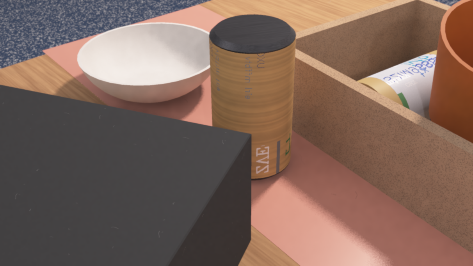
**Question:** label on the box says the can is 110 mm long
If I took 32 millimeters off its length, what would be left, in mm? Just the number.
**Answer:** 78

